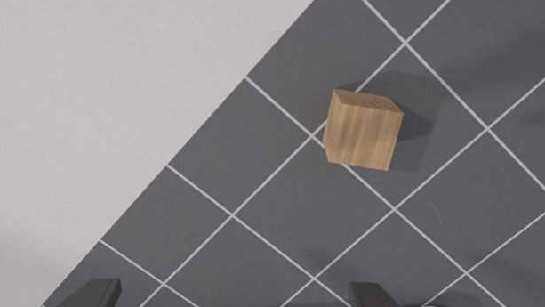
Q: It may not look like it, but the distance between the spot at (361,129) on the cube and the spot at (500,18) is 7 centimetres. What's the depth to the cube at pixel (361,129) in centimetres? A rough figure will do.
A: about 16 centimetres
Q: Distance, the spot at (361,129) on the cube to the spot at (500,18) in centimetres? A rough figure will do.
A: 7 centimetres
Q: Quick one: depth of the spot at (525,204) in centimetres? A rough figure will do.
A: about 20 centimetres
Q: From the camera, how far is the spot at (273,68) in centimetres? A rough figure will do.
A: about 17 centimetres
